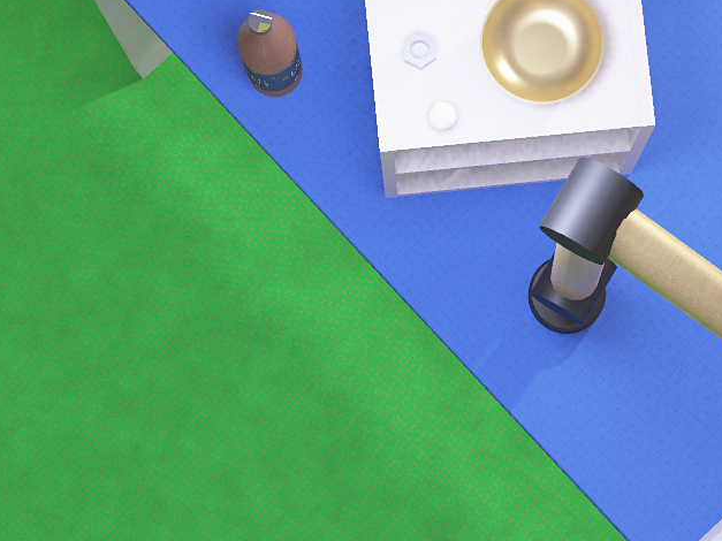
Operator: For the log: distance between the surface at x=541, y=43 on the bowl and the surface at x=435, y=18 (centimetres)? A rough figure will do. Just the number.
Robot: 13
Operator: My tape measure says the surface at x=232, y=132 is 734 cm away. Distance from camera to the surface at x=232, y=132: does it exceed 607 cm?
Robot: yes
